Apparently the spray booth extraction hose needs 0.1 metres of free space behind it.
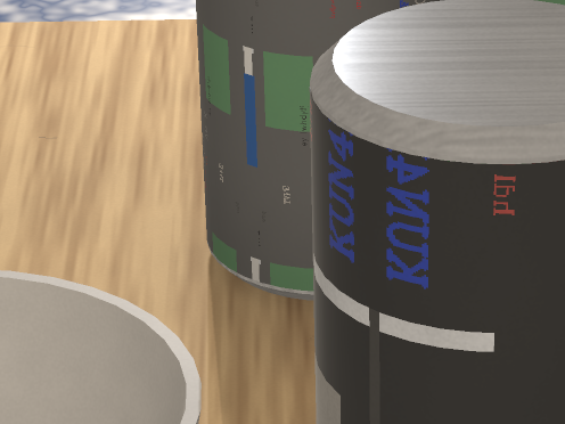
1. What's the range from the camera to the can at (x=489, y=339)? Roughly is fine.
0.38 metres.
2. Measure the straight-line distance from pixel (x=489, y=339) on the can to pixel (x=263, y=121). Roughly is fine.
0.17 metres.
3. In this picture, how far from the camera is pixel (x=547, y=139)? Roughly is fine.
0.36 metres.
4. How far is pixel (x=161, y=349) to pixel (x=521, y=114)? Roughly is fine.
0.12 metres.
